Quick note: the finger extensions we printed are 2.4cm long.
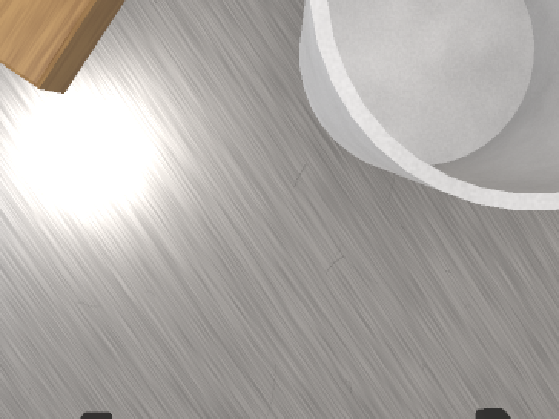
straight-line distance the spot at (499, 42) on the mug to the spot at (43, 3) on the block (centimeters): 14.3
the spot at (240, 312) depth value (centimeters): 22.2
